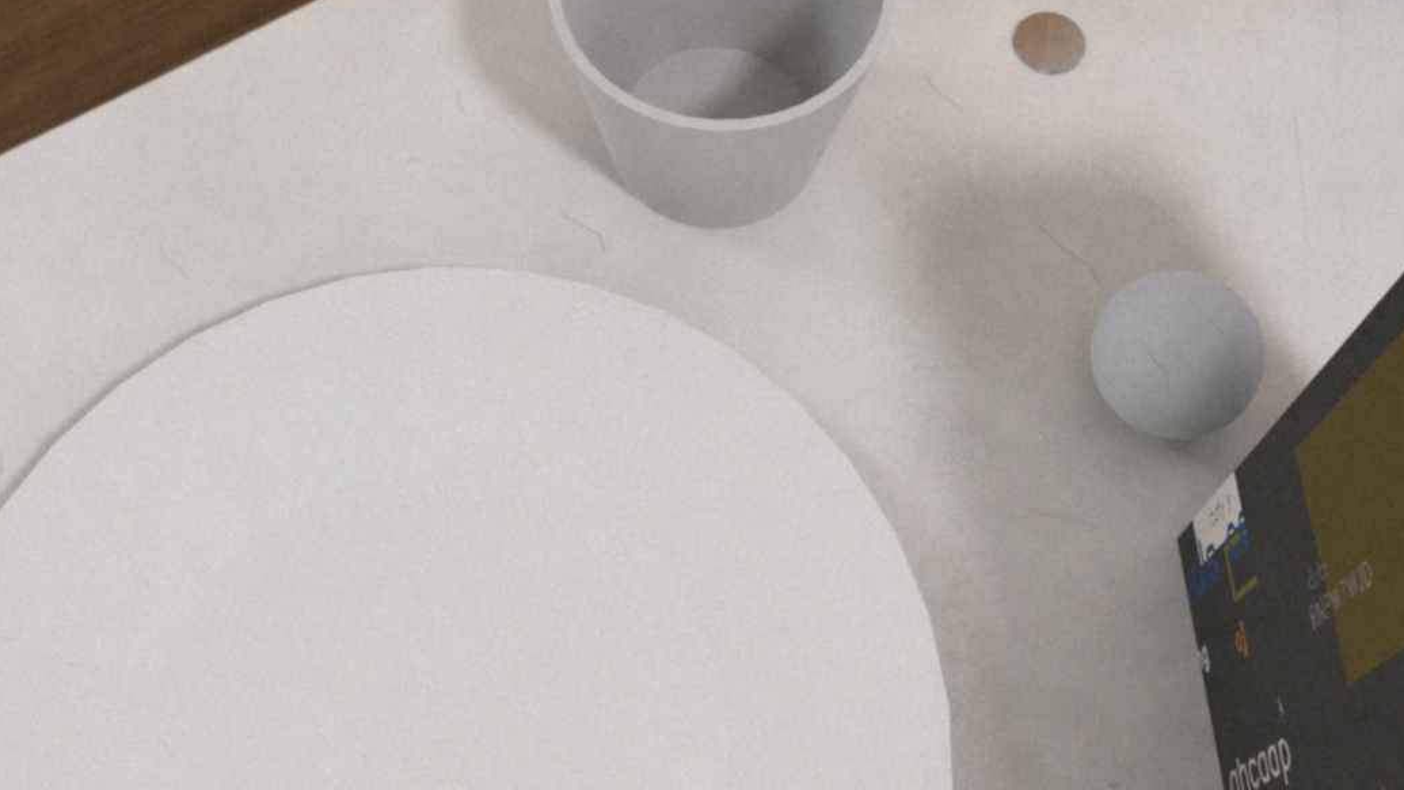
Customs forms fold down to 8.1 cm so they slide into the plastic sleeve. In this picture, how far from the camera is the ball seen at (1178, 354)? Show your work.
Real size ≈ 4.2 cm
Opposite edges: (1091, 354), (1264, 354)
Apparent size = 1264 - 1091 = 173 px
Focal length ≈ 1740 px
Distance = focal length * real size / apparent size = 1740 * 4.2 / 173 = 42.2 cm
